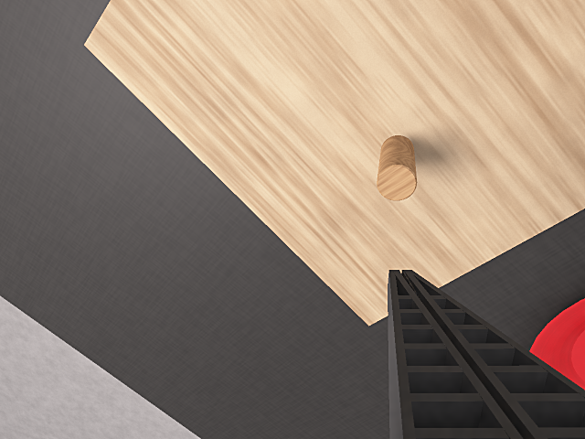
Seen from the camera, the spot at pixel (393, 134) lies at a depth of 310 mm.
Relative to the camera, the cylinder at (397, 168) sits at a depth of 256 mm.
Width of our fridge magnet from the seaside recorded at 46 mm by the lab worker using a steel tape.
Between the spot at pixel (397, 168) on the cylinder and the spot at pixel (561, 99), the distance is 126 mm.
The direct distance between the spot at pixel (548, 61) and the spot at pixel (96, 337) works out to 537 mm.
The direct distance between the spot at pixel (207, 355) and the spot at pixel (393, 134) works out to 328 mm.
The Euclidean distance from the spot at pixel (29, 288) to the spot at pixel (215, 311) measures 240 mm.
